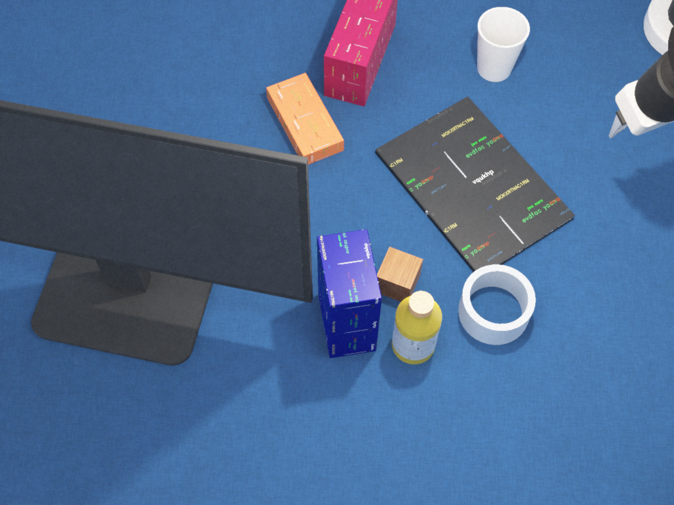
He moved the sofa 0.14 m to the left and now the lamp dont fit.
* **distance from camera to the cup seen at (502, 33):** 1.51 m
